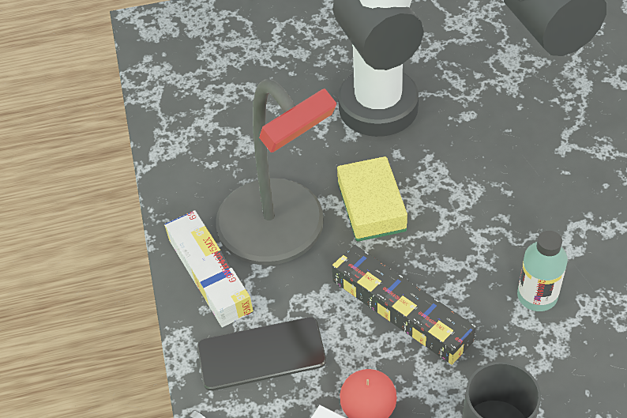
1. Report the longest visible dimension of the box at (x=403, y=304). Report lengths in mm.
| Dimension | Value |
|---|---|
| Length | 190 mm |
From what you told me, 190 millimetres.
